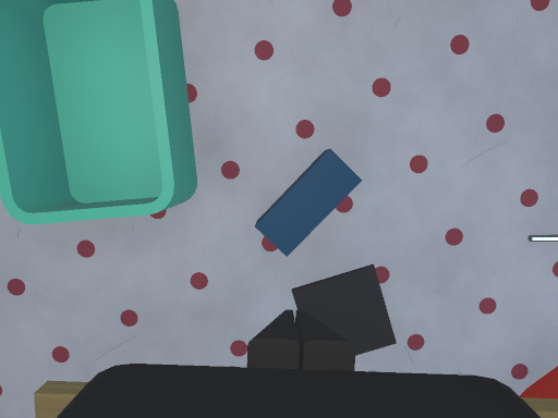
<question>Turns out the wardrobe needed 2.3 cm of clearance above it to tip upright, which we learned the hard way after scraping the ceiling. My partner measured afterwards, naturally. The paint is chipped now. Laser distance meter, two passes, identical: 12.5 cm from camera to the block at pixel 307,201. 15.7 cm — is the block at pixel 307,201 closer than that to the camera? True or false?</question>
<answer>true</answer>
